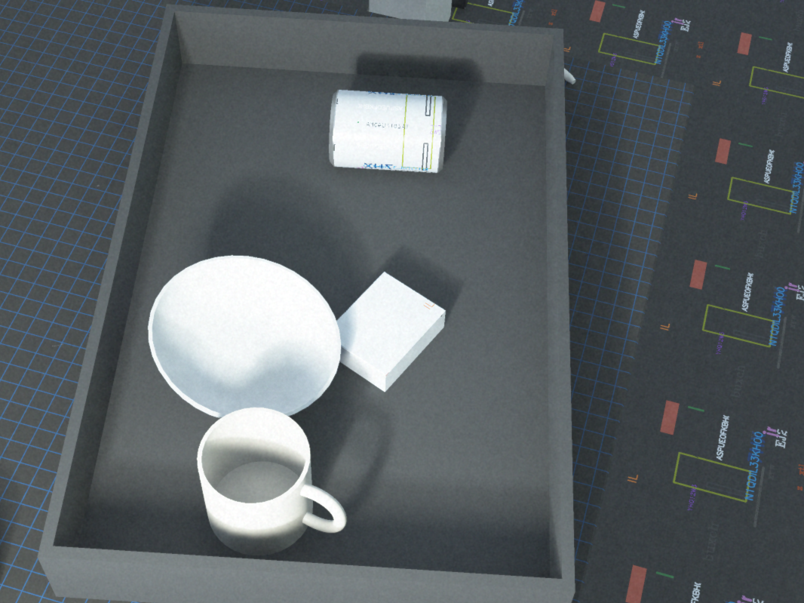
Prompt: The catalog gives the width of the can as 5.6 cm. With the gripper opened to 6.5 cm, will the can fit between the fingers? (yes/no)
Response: yes

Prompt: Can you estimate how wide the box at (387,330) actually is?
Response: approx. 7 cm

